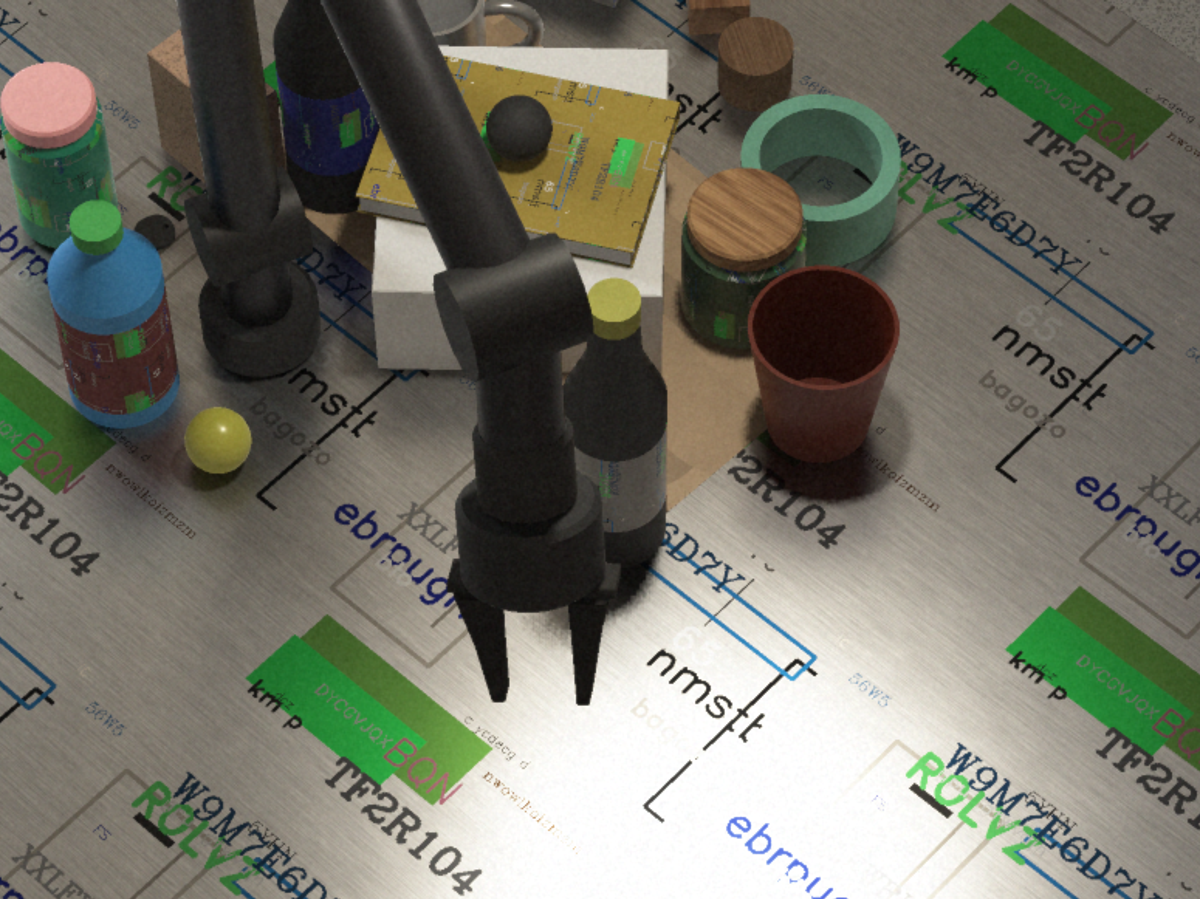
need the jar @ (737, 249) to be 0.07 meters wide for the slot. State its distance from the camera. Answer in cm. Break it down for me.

Real size ~ 7.3 cm
Endpoints: (682, 258), (804, 258)
Apparent size = 804 - 682 = 122 px
Focal length ~ 4220 px
Distance from the camera = focal length * real size / apparent size = 4220 * 7.3 / 122 = 252.5 cm
